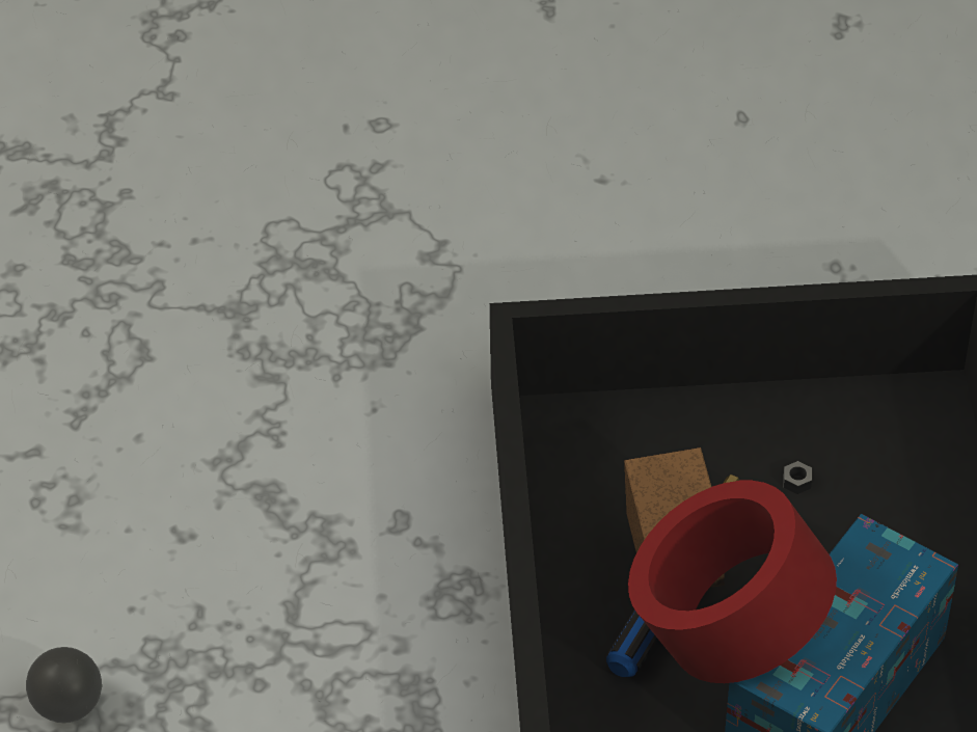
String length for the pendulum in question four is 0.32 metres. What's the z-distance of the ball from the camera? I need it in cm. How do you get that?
Physical span ≈ 4.1 cm
Endpoints: (26, 684), (101, 684)
Span in pixels = 101 - 26 = 75 px
Focal length ≈ 2940 px
Depth = focal length * physical span / span in pixels = 2940 * 4.1 / 75 = 160.7 cm
